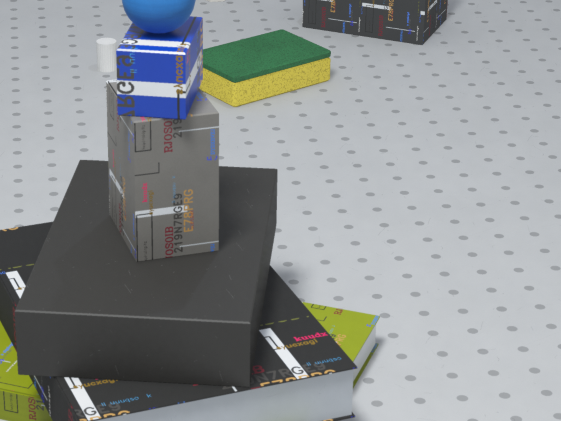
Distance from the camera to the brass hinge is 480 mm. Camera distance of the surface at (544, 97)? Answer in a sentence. It's roughly 1542 mm from the lens.
